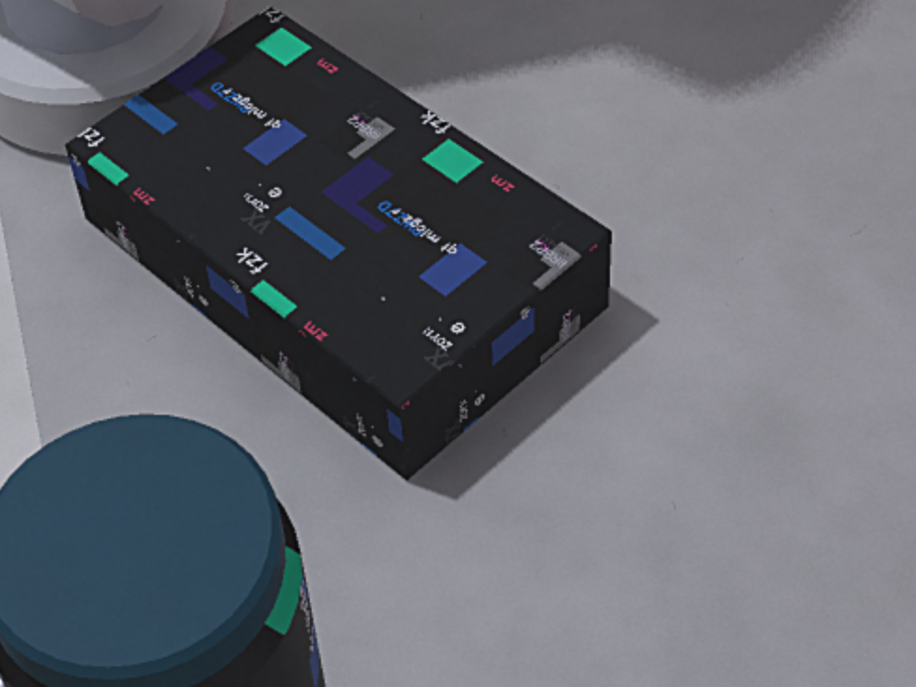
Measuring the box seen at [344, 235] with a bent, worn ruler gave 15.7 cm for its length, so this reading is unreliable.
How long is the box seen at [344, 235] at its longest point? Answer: 17.2 cm
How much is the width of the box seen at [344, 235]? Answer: 10.4 cm
